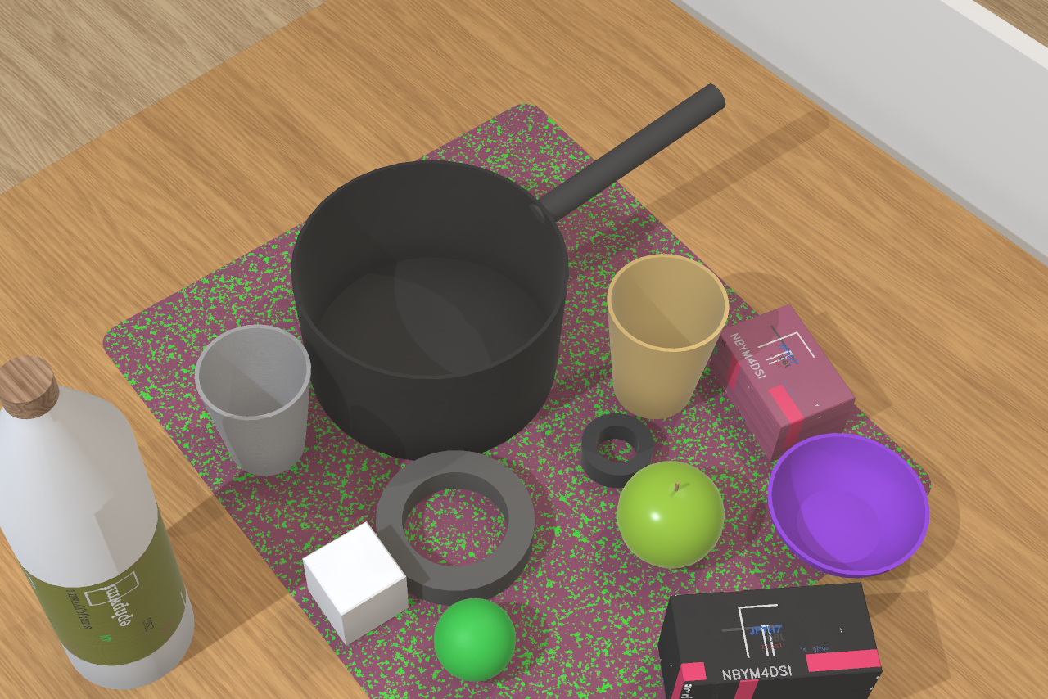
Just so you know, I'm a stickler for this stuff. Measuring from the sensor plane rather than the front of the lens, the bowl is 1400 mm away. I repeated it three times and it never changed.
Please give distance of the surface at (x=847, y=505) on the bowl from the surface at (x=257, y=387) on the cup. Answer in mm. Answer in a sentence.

The 3D distance between the surface at (x=847, y=505) on the bowl and the surface at (x=257, y=387) on the cup comes to 554 mm.

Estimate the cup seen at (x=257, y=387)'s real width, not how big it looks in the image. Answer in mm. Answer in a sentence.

The cup seen at (x=257, y=387) measures 96 mm across.

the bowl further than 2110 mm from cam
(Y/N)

N.

